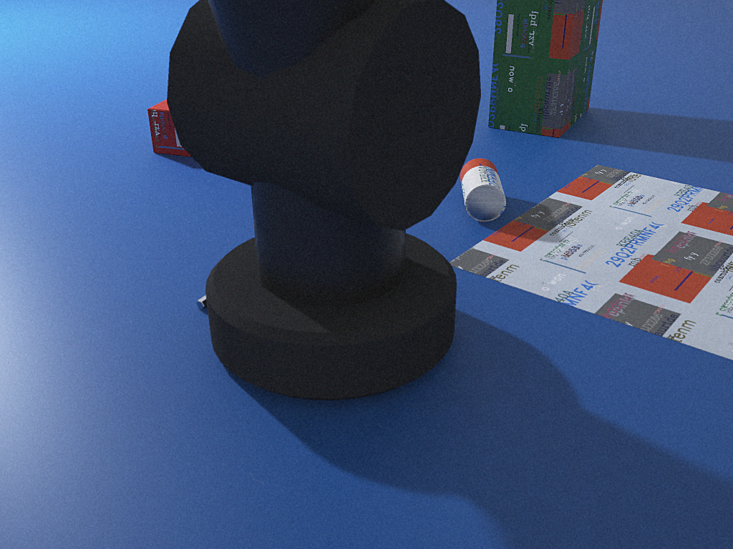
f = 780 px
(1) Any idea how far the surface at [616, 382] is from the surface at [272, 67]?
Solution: 20.3 cm
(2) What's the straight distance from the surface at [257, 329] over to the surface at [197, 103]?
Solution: 9.7 cm
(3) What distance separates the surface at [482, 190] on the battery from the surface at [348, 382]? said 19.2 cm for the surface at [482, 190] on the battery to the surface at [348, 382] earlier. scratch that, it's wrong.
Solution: 20.8 cm
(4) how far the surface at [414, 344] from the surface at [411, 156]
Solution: 8.2 cm
